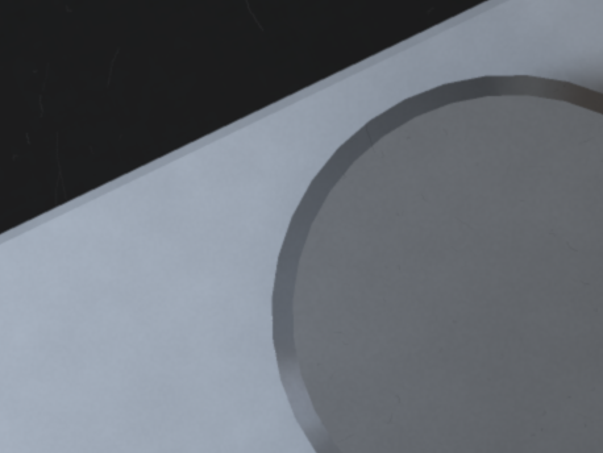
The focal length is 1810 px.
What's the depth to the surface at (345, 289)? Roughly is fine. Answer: The depth of the surface at (345, 289) is 32 centimetres.
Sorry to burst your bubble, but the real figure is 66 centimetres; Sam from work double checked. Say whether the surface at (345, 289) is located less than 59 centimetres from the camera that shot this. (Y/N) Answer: N
